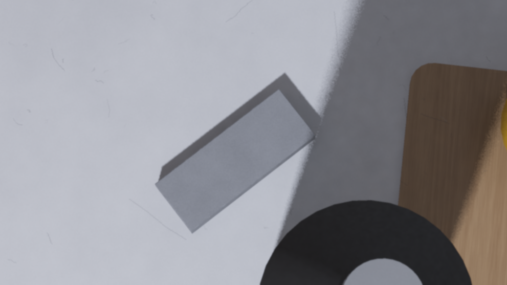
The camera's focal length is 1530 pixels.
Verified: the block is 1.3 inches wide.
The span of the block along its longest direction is 3.3 inches.
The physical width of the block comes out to 1.3 inches.
